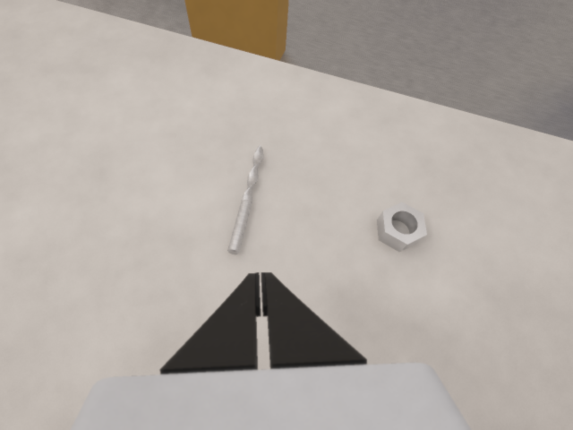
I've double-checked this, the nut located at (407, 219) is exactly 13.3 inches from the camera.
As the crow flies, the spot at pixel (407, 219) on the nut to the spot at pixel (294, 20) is 86.6 inches.
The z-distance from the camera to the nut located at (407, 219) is 13.3 inches.
